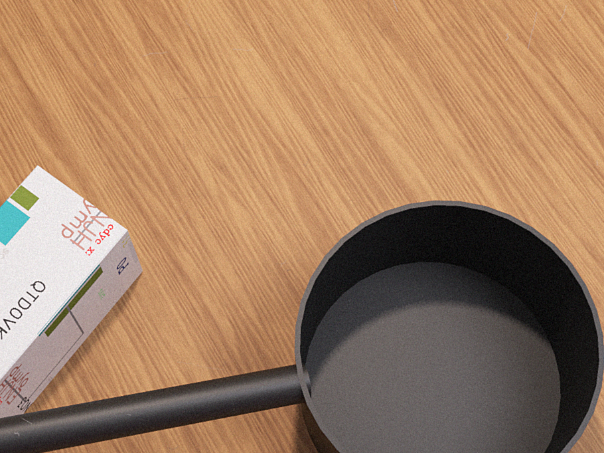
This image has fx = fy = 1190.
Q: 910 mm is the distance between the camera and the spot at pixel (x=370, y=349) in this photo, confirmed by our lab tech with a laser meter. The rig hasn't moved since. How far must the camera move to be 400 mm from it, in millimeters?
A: Going by the figure you gave, it's 510 mm.
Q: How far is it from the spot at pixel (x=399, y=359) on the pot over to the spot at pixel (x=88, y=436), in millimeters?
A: Straight line: 261 mm.
